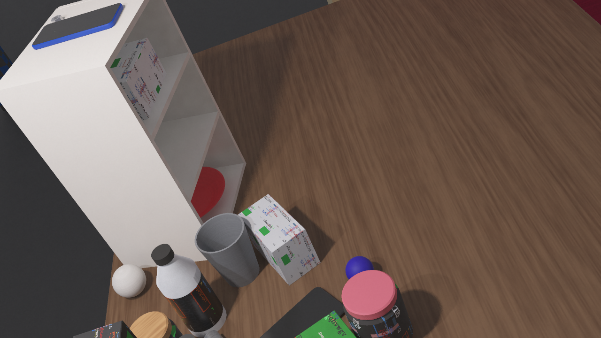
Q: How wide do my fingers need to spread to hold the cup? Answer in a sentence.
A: The cup measures 7.3 centimeters across.
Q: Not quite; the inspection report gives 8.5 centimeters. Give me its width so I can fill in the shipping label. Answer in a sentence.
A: Edge to edge, the cup spans 8.5 centimeters.
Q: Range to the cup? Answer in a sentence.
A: Along the camera's viewing axis, the cup is 116.8 centimeters out.
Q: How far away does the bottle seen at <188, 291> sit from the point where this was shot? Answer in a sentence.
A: The distance between the lens and the bottle seen at <188, 291> is 109.5 centimeters.
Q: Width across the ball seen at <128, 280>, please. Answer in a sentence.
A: Edge to edge, the ball seen at <128, 280> spans 6.4 centimeters.
